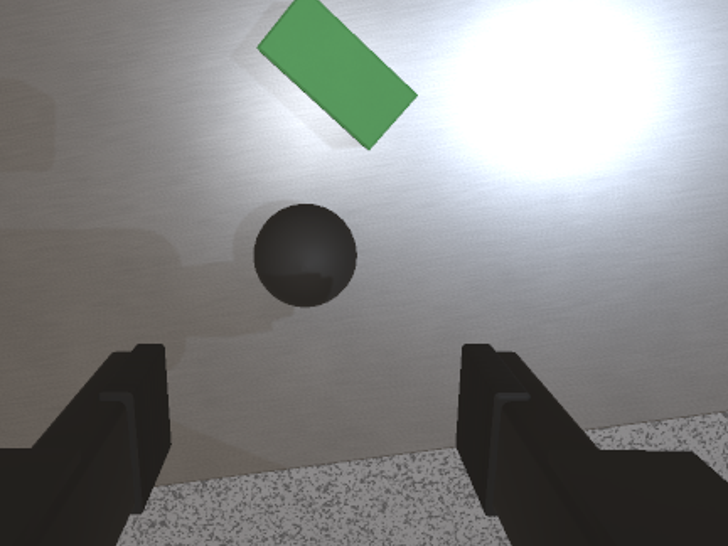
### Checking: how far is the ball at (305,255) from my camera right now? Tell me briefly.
It's 8.5 in away.

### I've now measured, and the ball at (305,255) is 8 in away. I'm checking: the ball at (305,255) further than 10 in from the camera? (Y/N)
N

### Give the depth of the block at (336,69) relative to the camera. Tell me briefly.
7.8 in from the camera.

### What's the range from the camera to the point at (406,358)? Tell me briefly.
That's 10 in.

